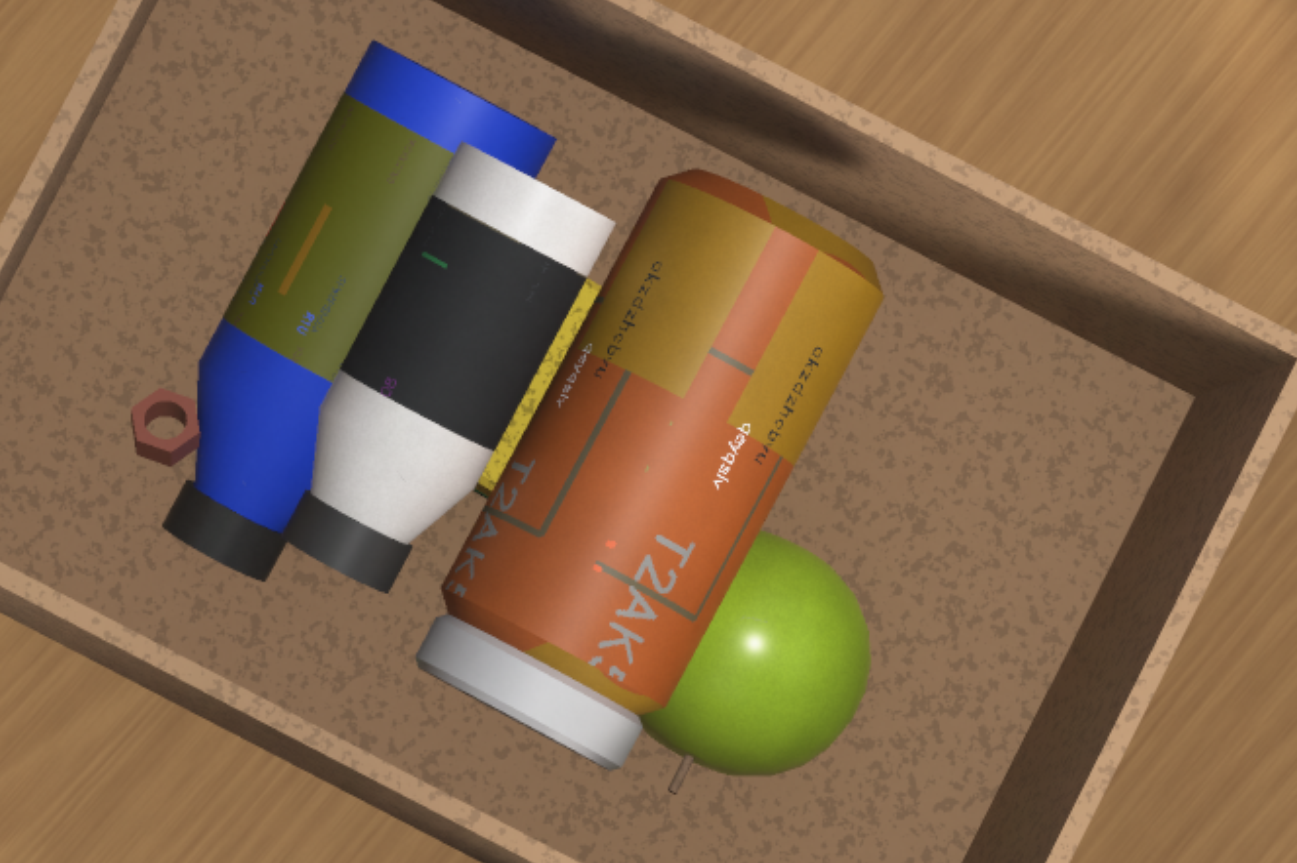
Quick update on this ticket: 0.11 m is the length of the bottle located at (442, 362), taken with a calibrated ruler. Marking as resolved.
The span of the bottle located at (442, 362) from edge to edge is 0.04 m.
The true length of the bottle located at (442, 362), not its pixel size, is 0.11 m.
